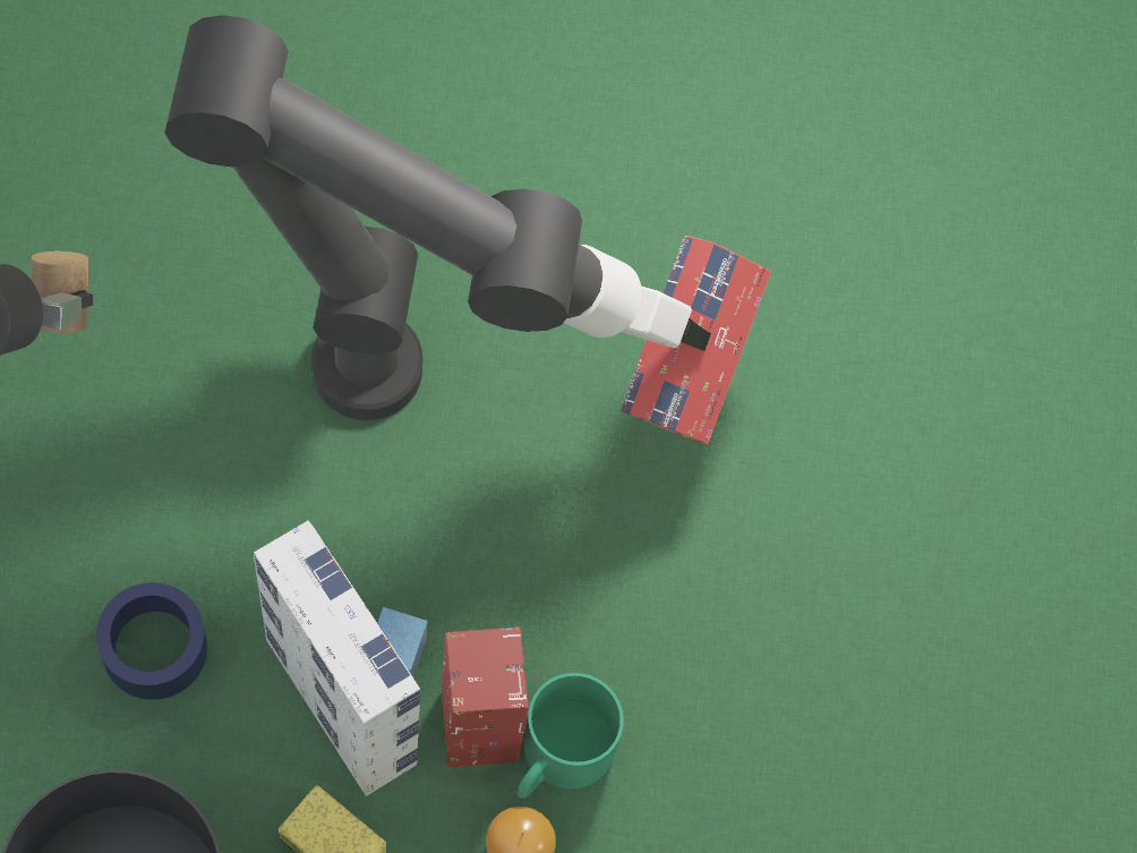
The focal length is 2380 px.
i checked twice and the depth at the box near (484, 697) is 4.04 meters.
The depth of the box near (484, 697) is 4.04 meters.
